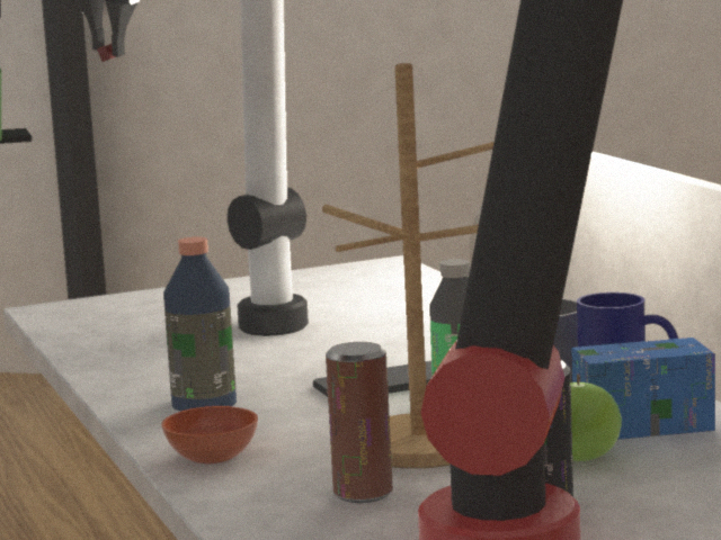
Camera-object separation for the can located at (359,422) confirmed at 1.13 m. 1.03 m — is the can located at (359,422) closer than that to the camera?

no

